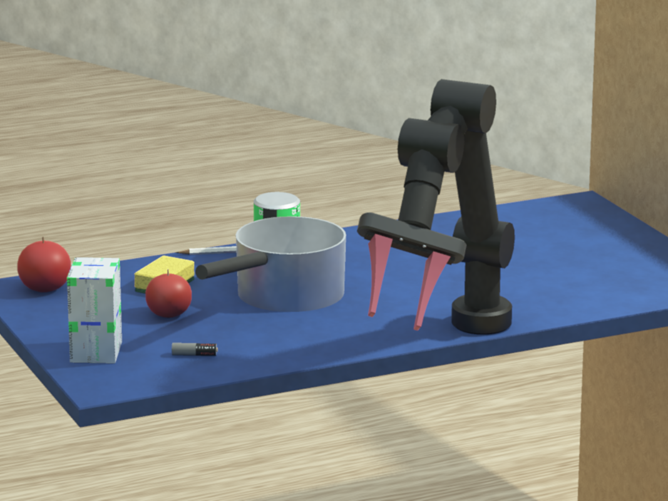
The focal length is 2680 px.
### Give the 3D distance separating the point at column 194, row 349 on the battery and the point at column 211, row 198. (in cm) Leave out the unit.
268

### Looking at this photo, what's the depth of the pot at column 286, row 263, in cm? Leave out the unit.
405

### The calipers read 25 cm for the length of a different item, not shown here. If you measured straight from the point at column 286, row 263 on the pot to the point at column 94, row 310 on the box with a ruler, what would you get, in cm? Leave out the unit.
34

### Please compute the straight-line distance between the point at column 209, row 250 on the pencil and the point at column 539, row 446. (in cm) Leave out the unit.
115

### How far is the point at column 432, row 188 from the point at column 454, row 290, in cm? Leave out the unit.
45

